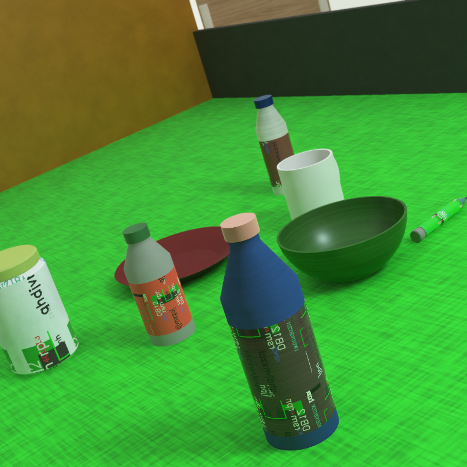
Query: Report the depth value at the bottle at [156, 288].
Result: 97.8 cm.
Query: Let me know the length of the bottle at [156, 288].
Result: 14.9 cm.
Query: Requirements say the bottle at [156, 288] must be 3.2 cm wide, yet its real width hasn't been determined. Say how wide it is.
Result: 5.6 cm.
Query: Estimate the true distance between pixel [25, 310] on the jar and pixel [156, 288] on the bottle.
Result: 16.2 cm.
